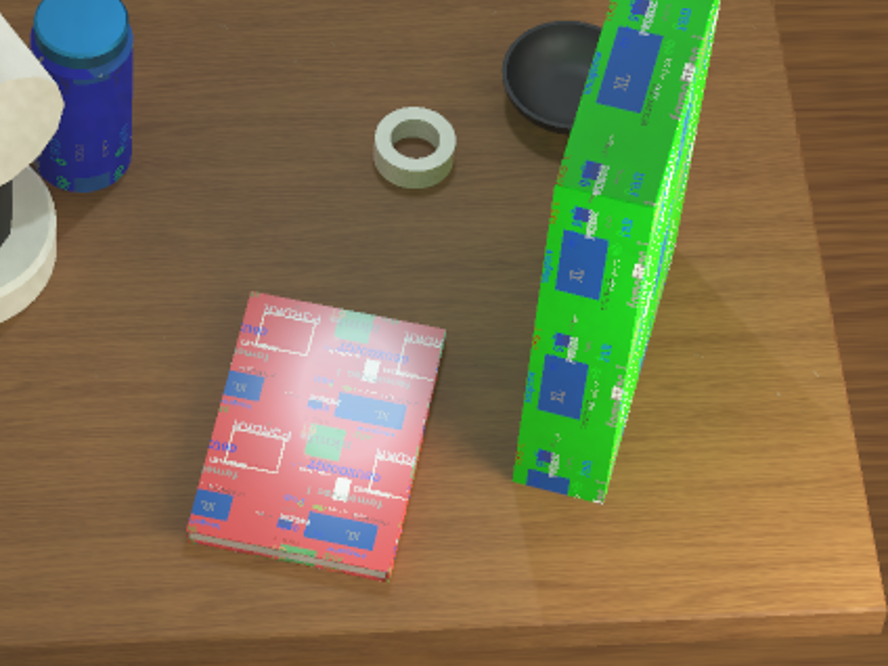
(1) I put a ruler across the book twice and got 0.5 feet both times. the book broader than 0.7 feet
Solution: Nope
